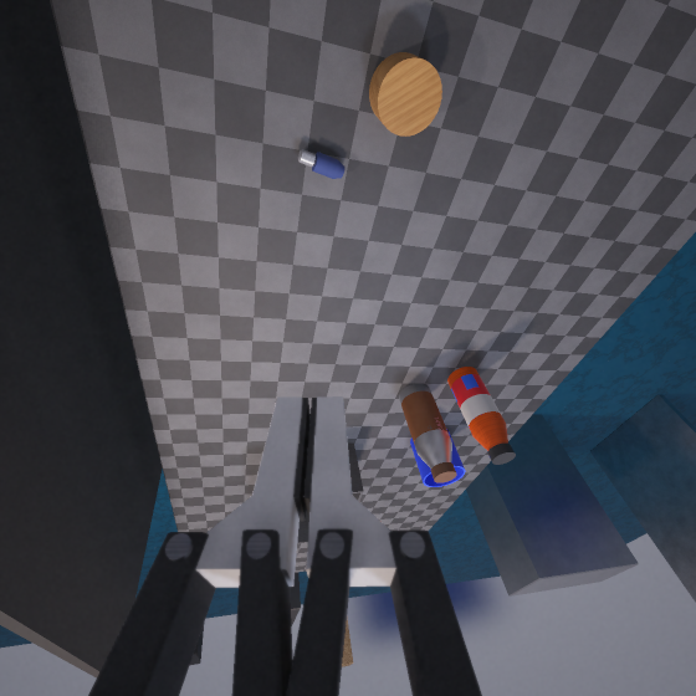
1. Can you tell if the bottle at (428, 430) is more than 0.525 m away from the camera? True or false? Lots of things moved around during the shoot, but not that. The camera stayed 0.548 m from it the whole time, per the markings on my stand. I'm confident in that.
True.
